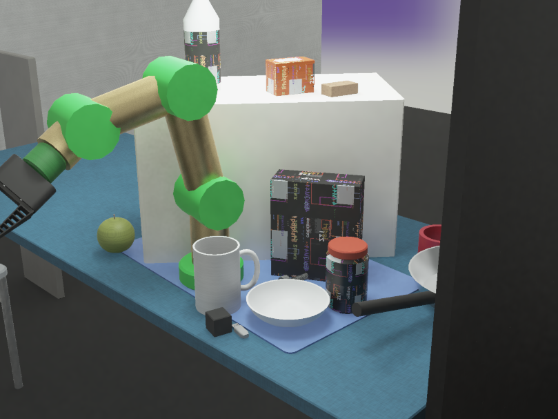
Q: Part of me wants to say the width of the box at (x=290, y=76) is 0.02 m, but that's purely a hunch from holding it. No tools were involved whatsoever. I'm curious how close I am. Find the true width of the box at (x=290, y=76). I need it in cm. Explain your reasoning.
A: Distance from the camera ≈ 134.1 cm
Edge pixels: (265, 76), (314, 76)
Apparent size = 314 - 265 = 49 px
Focal length ≈ 700 px
Physical size = distance from the camera · apparent size / focal length = 134.1 · 49 / 700 = 9.4 cm
